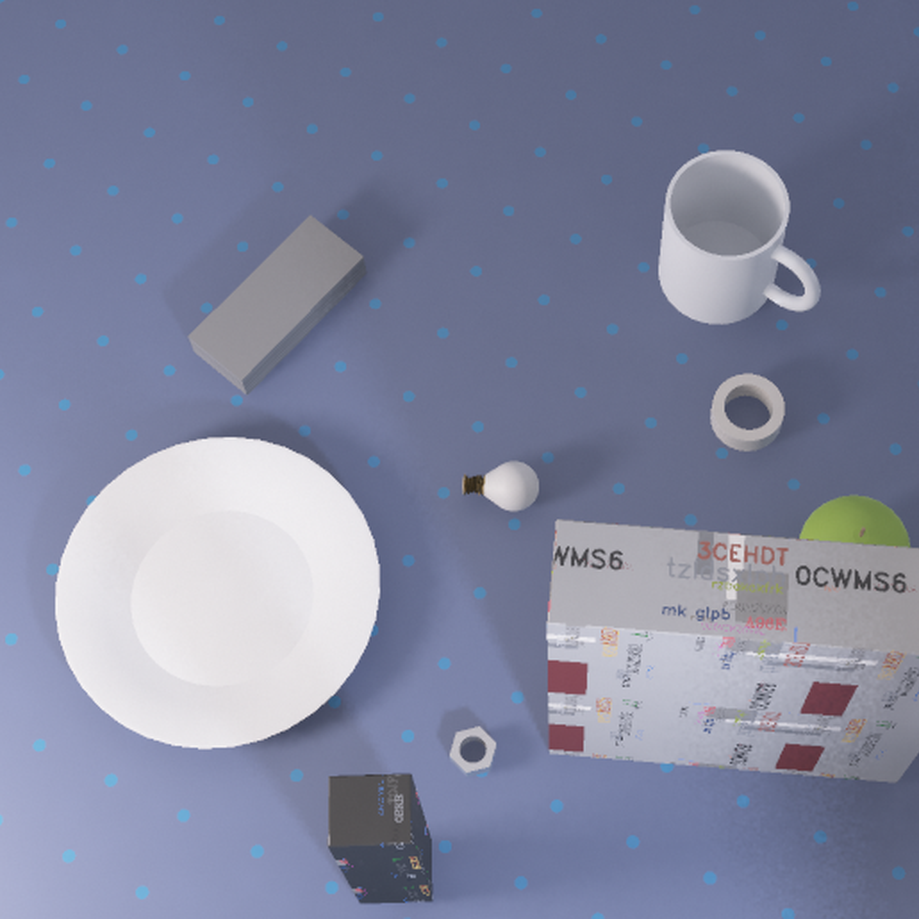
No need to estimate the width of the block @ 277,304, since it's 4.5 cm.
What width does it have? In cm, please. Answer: The physical width of the block @ 277,304 comes out to 4.5 cm.
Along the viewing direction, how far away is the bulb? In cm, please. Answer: In camera coordinates, the bulb has a depth of 108.8 cm.
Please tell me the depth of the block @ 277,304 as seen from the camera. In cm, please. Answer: The range from the camera to the block @ 277,304 is 113.4 cm.
